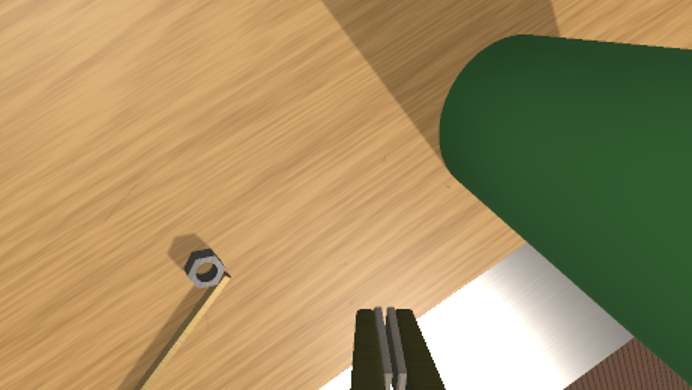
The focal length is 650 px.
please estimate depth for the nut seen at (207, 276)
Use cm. Depth: 18.4 cm.
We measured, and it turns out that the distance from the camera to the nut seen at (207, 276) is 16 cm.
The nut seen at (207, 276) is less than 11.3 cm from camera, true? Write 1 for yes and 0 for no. 0
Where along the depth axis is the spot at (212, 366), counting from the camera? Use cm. That's 17.4 cm.
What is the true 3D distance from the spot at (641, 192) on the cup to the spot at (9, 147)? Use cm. Straight line: 12.1 cm.
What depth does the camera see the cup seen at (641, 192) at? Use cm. That's 11.4 cm.
